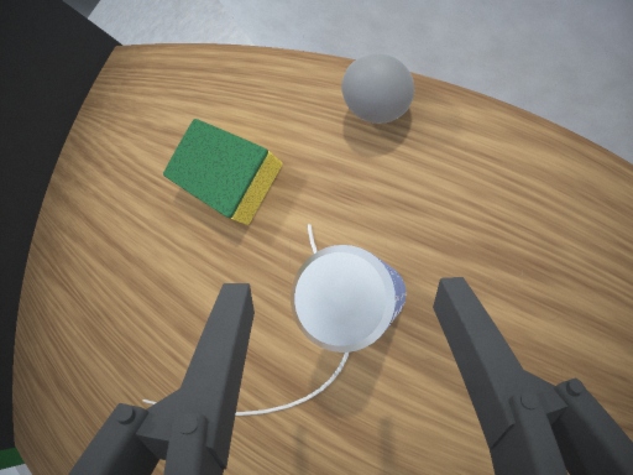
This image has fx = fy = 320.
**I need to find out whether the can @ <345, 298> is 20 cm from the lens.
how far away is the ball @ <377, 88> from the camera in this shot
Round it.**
~24 cm.

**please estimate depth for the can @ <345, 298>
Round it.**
~15 cm.

